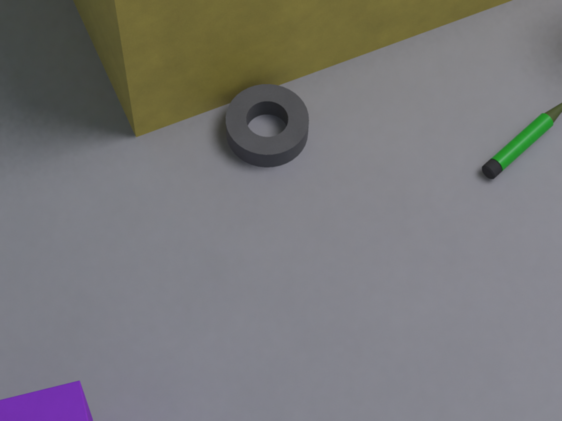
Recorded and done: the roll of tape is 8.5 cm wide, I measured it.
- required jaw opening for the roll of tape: 8.5 cm
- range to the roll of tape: 133.7 cm
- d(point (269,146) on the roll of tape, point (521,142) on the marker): 26.1 cm
